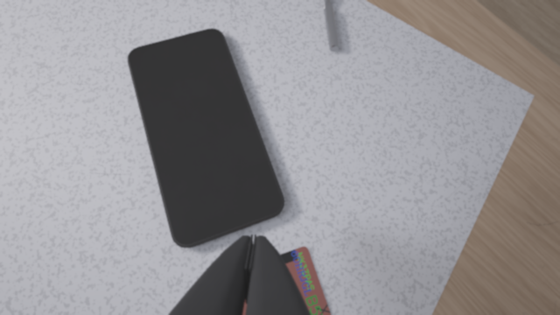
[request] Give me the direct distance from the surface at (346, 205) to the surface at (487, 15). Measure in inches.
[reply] 8.6
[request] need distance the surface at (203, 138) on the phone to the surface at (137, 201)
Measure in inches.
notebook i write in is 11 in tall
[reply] 2.4
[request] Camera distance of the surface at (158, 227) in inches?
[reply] 7.4
